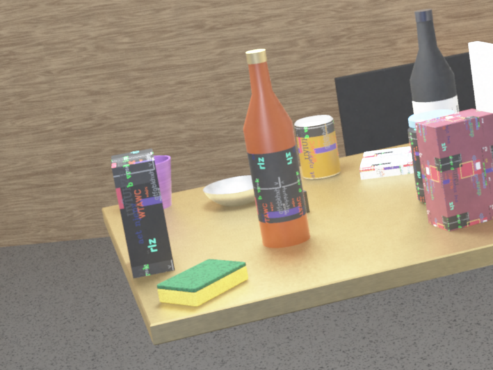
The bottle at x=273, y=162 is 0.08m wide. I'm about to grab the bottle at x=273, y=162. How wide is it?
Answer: 0.08m
